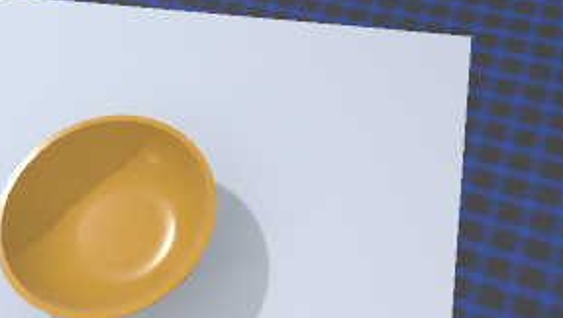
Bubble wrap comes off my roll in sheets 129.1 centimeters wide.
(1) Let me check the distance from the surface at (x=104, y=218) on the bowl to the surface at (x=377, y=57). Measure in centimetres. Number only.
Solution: 14.9
